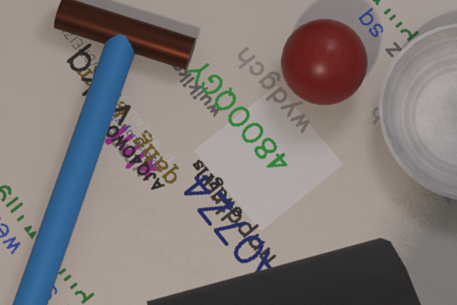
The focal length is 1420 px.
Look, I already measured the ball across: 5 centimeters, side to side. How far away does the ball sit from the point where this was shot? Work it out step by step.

Actual size ≈ 5.0 cm (given)
Endpoints: (281, 62), (367, 62)
Size in pixels = 367 − 281 = 86 px
Distance = focal length × actual size / size in pixels = 1420 × 5.0 / 86 = 82.6 cm
